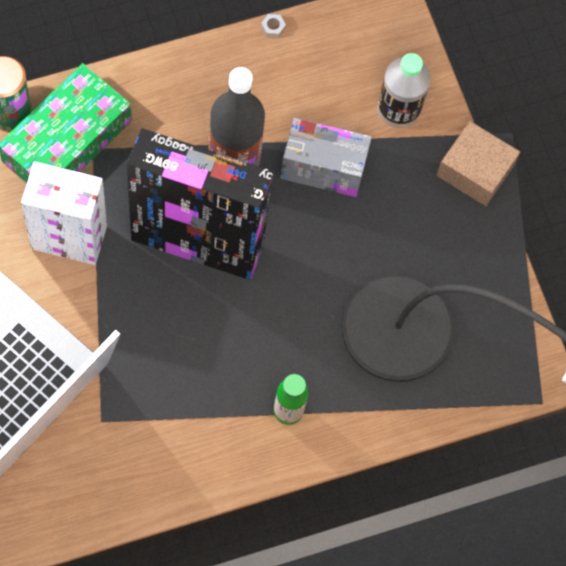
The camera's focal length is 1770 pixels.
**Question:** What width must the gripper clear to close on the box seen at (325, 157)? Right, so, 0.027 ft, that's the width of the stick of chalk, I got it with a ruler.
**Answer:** roughly 0.4 ft

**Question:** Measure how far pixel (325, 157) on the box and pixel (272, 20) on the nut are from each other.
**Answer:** It comes to 0.9 ft.

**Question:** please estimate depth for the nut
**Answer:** I'd say 8.9 ft.

